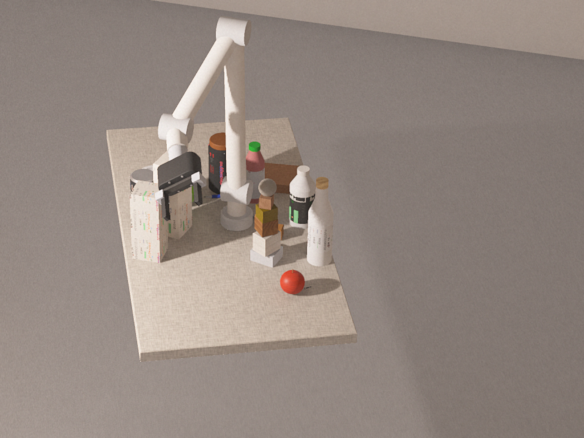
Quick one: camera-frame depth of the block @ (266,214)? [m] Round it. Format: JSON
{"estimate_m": 4.1}

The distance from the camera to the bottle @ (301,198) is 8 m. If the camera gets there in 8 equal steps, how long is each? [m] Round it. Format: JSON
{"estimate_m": 1}

